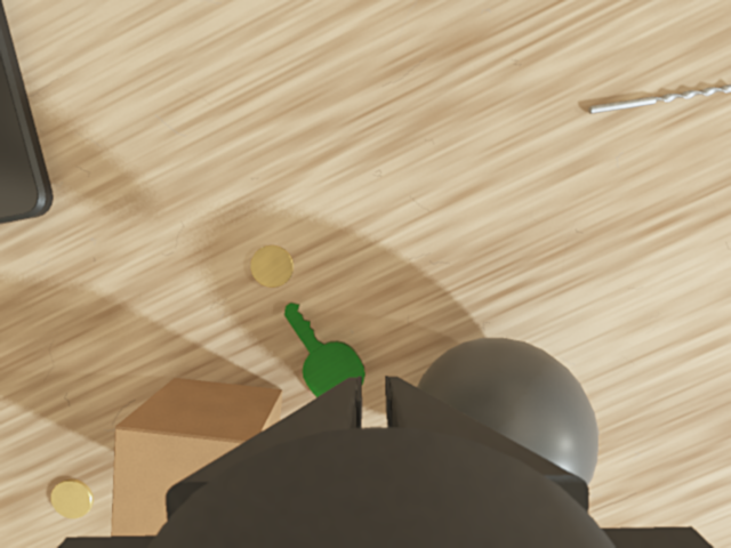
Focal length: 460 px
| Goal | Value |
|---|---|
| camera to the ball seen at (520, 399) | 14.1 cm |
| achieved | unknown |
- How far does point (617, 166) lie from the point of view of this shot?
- About 18.9 cm
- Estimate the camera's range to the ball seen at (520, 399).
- About 14.2 cm
